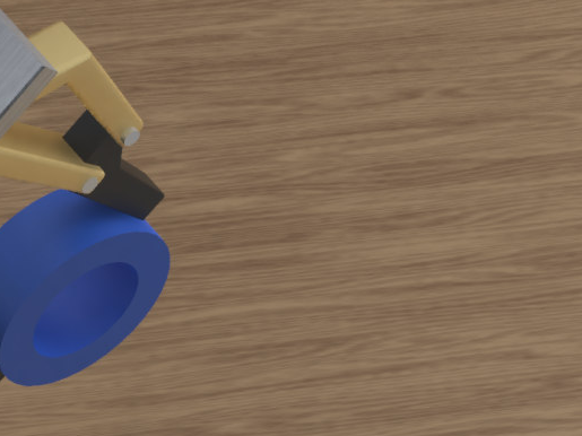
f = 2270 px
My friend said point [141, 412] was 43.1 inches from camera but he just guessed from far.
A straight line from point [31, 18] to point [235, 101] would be 7.7 inches long.
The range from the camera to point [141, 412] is 68.3 inches.
